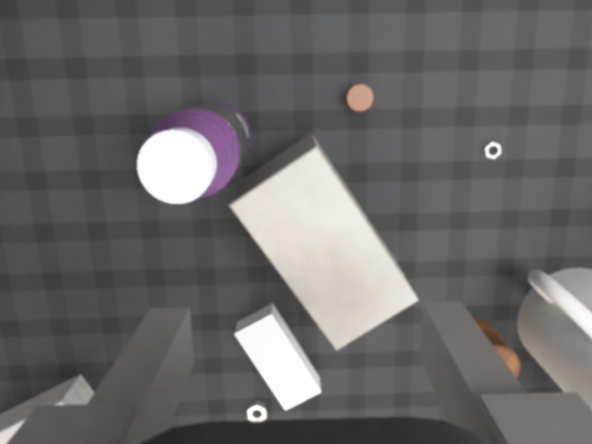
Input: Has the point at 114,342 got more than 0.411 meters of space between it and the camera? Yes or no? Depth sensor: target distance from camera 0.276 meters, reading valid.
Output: No.
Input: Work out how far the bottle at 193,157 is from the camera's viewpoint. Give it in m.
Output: About 0.153 meters.
